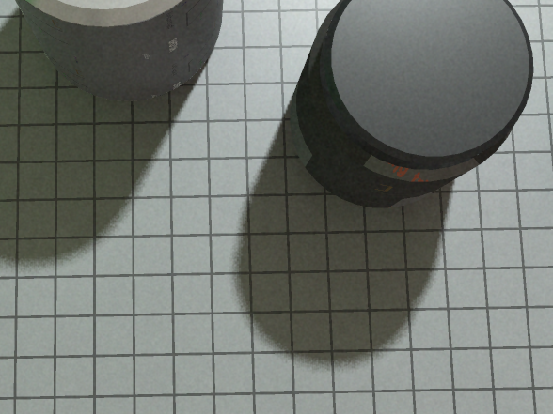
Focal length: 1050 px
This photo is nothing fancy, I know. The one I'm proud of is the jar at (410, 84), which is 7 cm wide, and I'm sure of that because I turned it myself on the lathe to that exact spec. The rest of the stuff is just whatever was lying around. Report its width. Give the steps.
Real span ≈ 7.0 cm (as stated)
Answer: 7.0 cm
